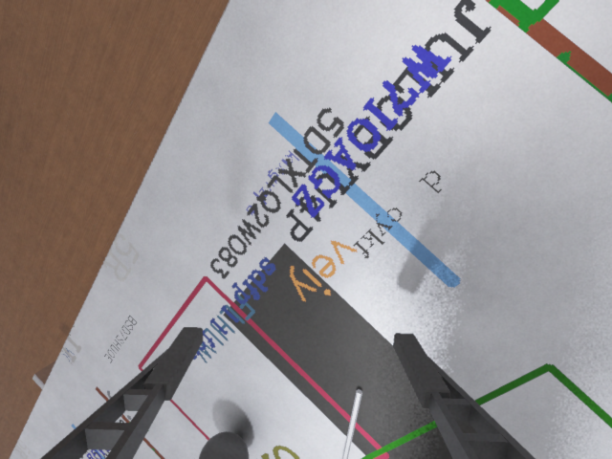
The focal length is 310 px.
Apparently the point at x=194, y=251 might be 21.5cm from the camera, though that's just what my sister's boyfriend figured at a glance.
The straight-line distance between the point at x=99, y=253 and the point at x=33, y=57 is 83.4cm.
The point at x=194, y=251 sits 18.5cm from the camera.
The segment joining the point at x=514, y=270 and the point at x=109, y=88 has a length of 140.8cm.
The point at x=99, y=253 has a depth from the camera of 143.4cm.
